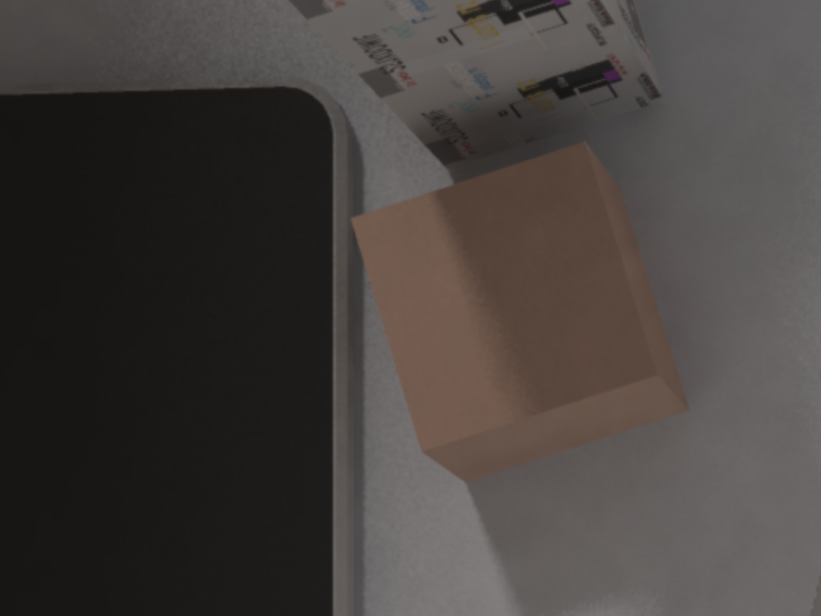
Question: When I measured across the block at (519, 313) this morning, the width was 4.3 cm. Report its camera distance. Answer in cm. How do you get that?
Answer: Real size = 4.3 cm (your figure)
Edge pixels: (393, 354), (646, 272)
Size in the image = √((646 - 393)² + (354 - 272)²) = 266 px
Focal length ≈ 4510 px
Depth = focal length · real size / size in the image = 4510 · 4.3 / 266 = 72.9 cm
